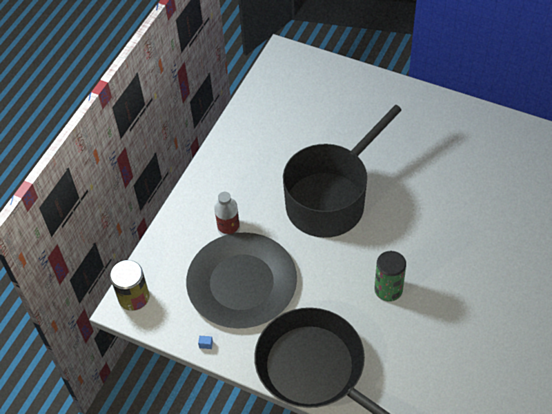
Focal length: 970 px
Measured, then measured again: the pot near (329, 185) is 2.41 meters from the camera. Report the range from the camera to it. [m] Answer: 2.41 meters.
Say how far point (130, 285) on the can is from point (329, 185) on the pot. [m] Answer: 0.57 meters.
